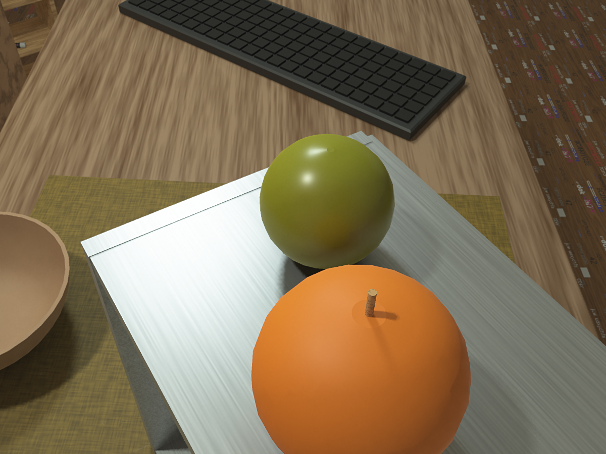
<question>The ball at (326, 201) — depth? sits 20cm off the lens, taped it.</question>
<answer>20cm from the camera.</answer>
